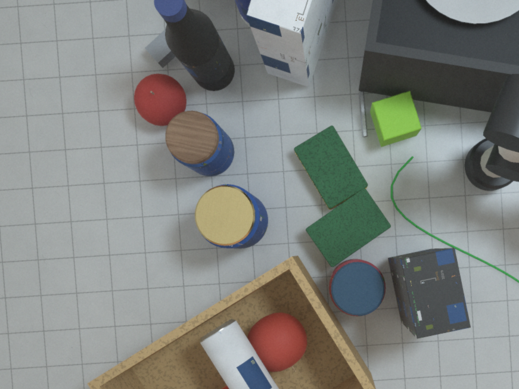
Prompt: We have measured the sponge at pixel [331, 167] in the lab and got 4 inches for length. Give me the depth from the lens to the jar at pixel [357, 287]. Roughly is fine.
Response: about 30 inches

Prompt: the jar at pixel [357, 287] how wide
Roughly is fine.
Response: about 3 inches

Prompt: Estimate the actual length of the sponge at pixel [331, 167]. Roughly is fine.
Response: 4 inches

